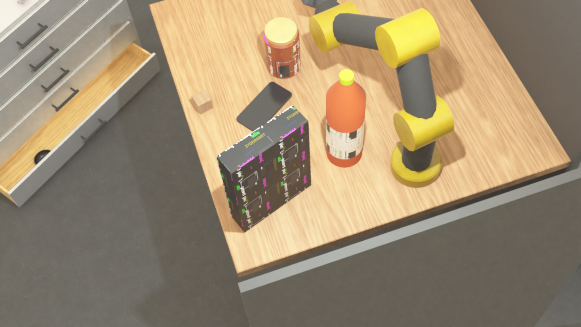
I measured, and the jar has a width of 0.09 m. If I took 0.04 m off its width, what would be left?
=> 0.05 m.
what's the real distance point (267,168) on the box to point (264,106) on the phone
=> 0.37 m.
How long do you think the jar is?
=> 0.17 m.
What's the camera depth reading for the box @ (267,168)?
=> 1.64 m.
